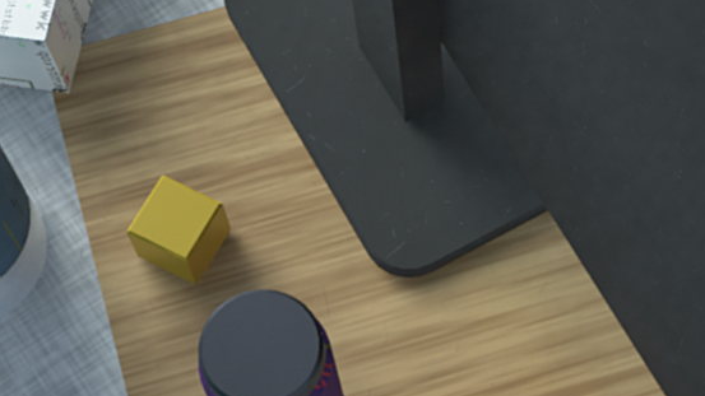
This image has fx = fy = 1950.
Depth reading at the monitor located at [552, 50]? roughly 82.7 centimetres
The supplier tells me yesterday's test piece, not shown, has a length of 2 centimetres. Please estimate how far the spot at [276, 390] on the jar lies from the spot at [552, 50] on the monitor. roughly 19.9 centimetres
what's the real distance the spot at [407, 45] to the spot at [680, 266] roughly 25.1 centimetres
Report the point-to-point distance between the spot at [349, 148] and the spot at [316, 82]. roughly 4.6 centimetres
